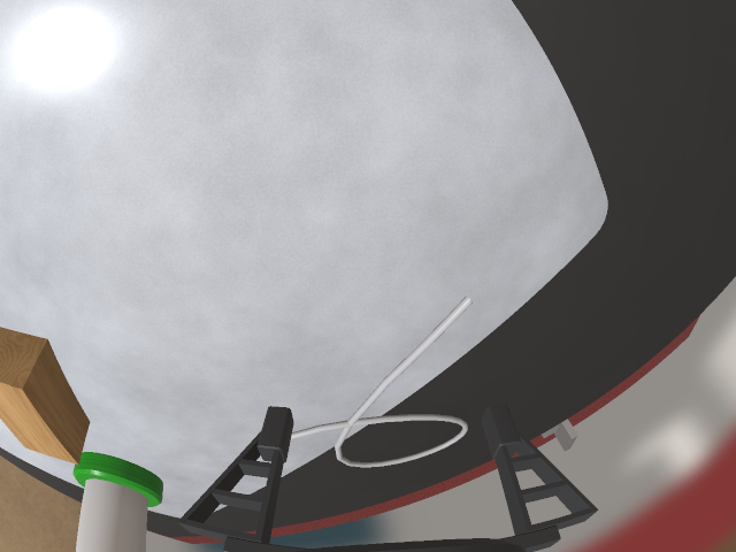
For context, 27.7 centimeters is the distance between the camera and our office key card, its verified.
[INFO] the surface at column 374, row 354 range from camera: 16.8 centimeters.
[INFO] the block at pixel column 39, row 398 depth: 10 centimeters.
